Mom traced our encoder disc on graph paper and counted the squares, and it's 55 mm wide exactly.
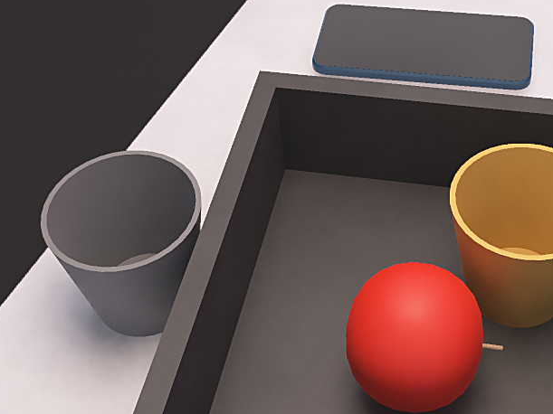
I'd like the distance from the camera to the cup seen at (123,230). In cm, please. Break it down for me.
True span: about 8.3 cm
Edge pixels: (44, 207), (188, 261)
Apparent span = sqrt((188 - 44)^2 + (261 - 207)^2) = 154 px
Focal length: about 1020 px
Distance = focal length * true span / apparent span = 1020 * 8.3 / 154 = 55.0 cm
